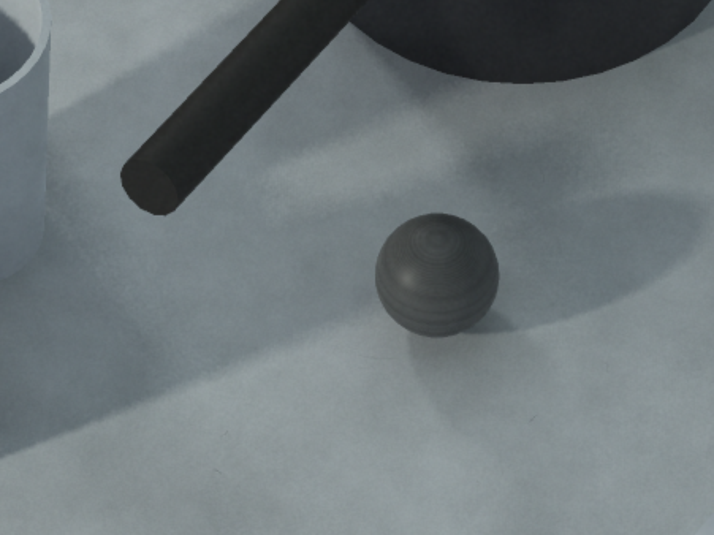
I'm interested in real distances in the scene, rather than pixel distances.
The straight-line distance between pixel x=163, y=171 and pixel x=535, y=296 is 0.18 m.
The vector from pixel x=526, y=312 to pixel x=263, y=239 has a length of 0.1 m.
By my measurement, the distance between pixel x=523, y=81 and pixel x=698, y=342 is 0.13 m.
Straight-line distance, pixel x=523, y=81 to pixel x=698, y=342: 0.13 m.
